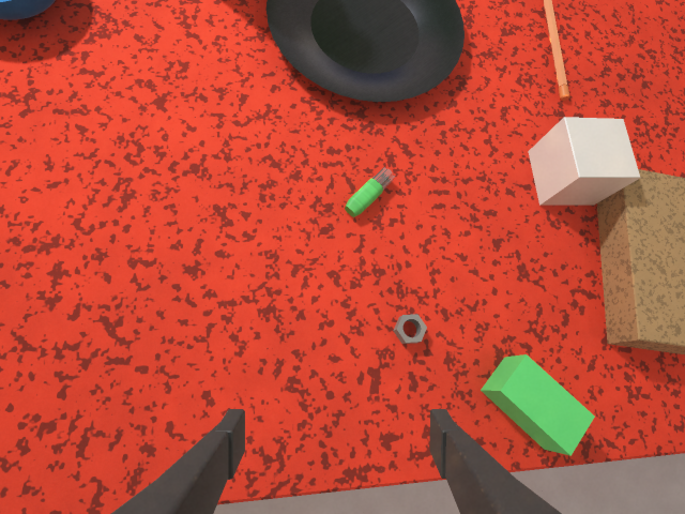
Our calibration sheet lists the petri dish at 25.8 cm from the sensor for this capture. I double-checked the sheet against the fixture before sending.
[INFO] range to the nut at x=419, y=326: 29.8 cm
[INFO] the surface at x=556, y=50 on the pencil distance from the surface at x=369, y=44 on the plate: 17.8 cm
